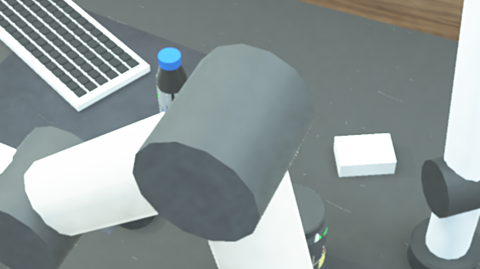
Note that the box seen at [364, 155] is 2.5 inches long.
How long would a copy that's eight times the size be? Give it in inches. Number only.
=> 20
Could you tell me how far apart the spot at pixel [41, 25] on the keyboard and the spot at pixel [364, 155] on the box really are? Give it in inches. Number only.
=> 17.9
